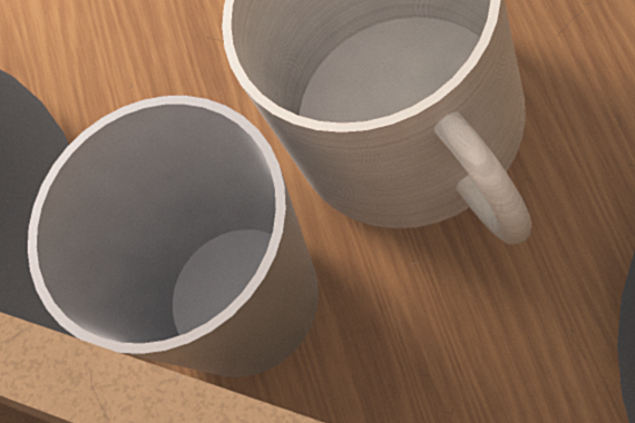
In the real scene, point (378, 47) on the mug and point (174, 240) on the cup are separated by 0.11 metres, point to point.
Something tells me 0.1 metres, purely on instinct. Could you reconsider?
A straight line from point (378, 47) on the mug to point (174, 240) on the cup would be 0.11 metres long.
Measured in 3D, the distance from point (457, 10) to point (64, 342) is 0.28 metres.
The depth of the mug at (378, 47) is 0.44 metres.
